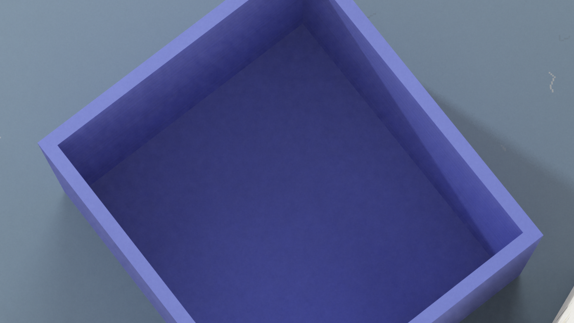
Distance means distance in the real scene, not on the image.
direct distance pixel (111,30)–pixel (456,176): 14 centimetres.
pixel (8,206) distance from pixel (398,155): 13 centimetres.
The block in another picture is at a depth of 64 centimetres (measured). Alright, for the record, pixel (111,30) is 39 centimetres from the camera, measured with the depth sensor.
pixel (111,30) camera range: 39 centimetres.
